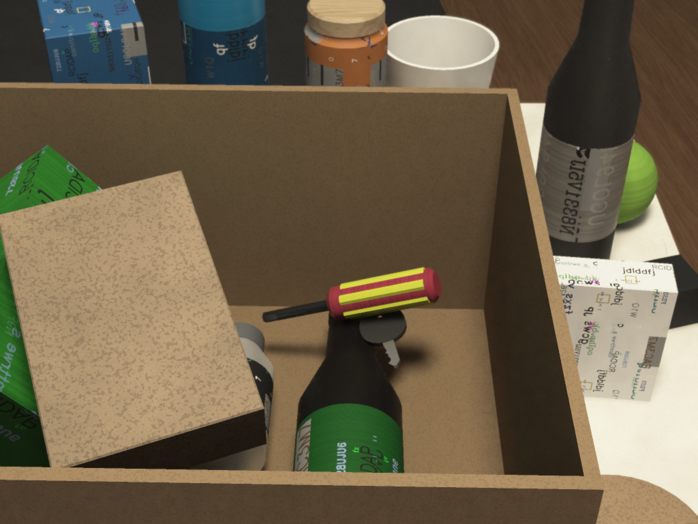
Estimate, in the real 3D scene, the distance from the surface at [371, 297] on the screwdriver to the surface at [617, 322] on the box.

about 14.6 centimetres

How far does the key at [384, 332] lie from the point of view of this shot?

about 62.7 centimetres

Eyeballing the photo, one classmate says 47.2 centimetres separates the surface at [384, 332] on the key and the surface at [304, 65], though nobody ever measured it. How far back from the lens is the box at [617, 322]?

about 62 centimetres

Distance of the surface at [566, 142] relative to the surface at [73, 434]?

about 38.1 centimetres

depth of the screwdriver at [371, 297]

about 62.2 centimetres

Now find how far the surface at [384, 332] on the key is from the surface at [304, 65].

about 44.7 centimetres

